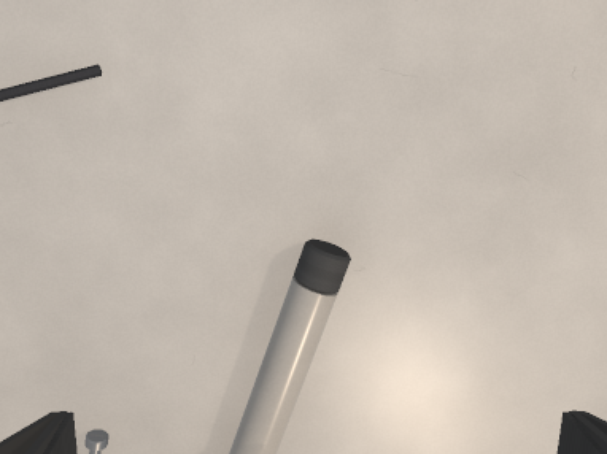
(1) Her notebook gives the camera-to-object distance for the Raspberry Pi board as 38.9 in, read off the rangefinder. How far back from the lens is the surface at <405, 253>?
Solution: 7.3 in
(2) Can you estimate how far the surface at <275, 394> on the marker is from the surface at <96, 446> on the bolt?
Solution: 2.6 in
